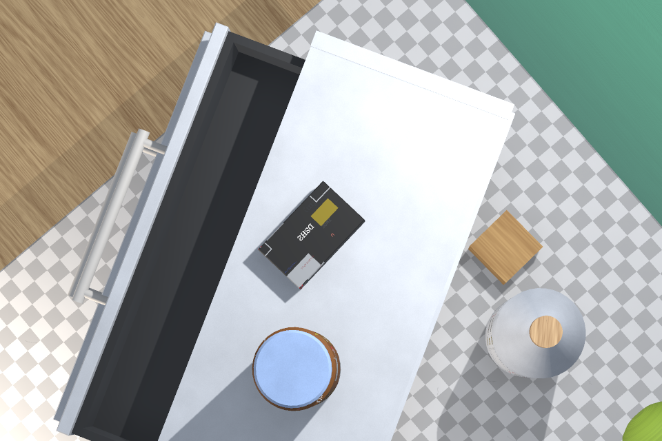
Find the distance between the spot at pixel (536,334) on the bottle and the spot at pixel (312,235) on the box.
0.26m.
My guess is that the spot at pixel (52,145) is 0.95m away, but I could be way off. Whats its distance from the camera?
2.95m.
